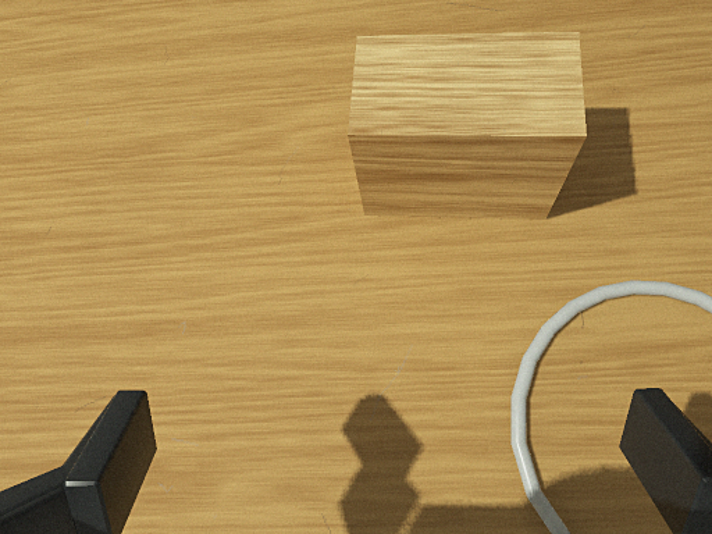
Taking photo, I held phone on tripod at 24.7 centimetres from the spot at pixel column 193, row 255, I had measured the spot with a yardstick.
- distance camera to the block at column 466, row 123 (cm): 18.4
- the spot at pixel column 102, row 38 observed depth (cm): 29.7
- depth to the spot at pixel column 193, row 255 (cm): 24.7
